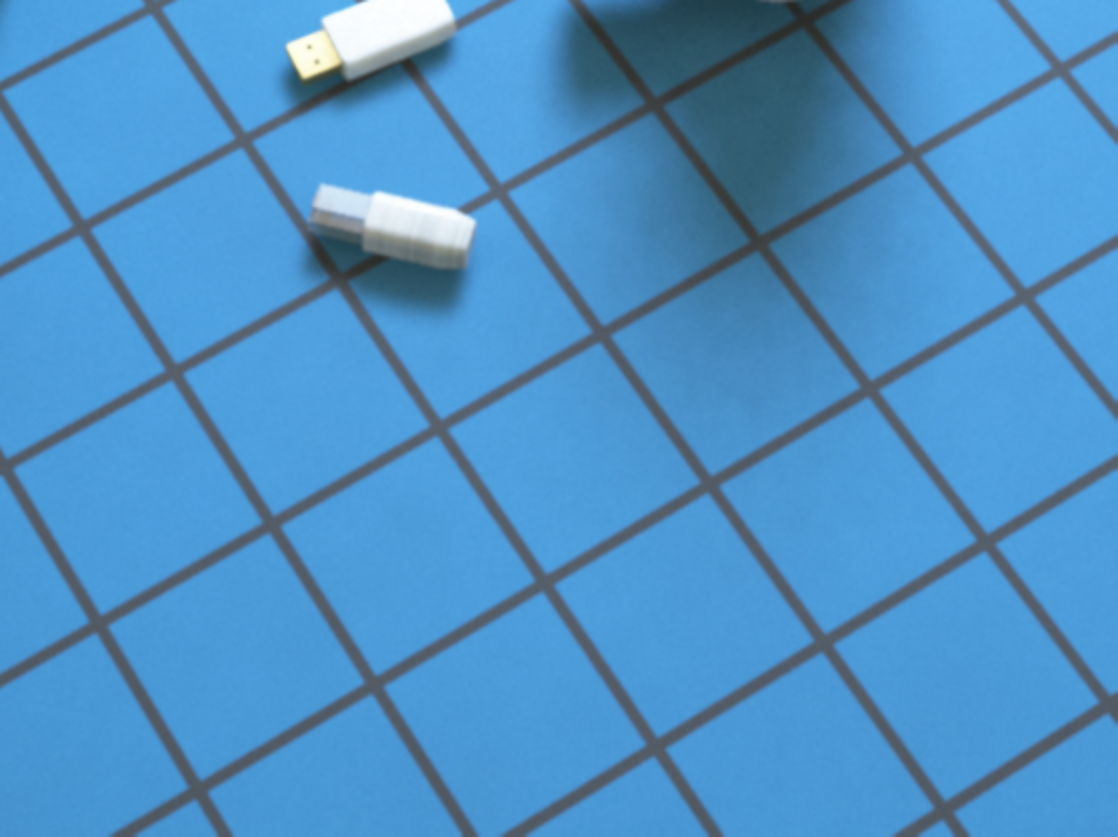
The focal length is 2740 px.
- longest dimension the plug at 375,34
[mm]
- around 46 millimetres
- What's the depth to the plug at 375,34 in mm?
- Somewhere near 759 millimetres.
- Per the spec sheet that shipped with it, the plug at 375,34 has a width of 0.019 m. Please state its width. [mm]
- 19 millimetres wide.
